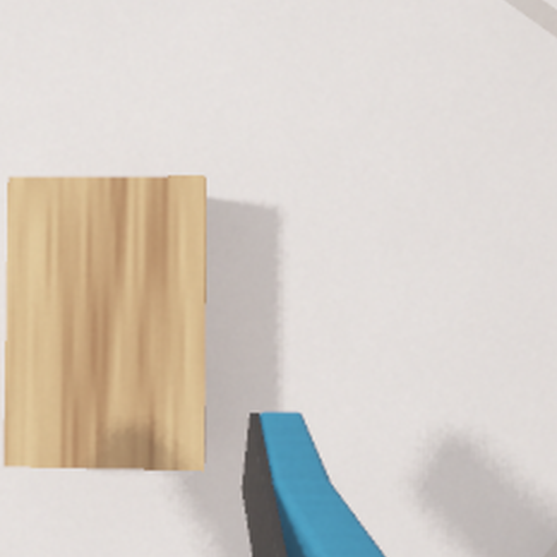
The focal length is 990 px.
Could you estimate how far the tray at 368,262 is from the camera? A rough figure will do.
0.27 meters
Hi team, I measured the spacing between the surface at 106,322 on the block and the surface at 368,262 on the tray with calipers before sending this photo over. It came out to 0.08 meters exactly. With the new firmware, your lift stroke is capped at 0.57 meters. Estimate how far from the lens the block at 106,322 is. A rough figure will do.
0.24 meters
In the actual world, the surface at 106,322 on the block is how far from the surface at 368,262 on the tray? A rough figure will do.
0.08 meters
